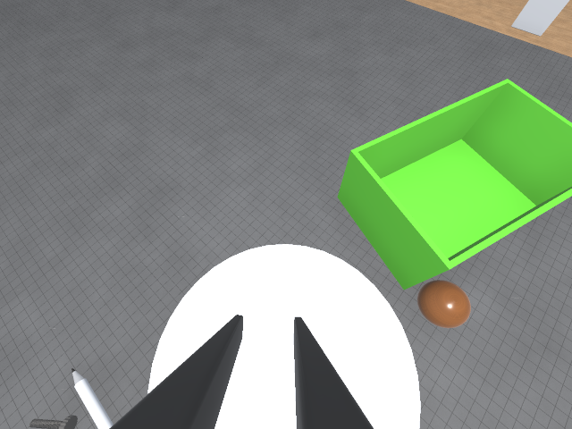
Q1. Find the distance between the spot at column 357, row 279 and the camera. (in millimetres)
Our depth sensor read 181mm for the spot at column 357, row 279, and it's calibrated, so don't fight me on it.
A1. 181mm.

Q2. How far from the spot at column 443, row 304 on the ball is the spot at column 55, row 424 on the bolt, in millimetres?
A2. 253mm.

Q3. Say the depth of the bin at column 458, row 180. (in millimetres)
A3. 227mm.

